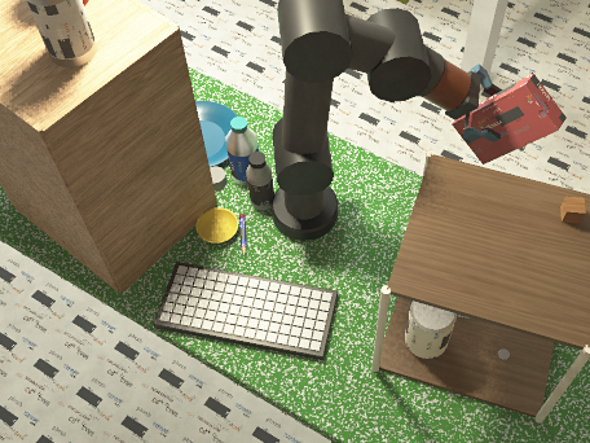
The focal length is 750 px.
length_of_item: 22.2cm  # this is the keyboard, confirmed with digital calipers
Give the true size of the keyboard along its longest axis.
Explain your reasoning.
Physical size = 22.2 cm (your figure)
There's nothing to calculate: the length is 22.2 cm.
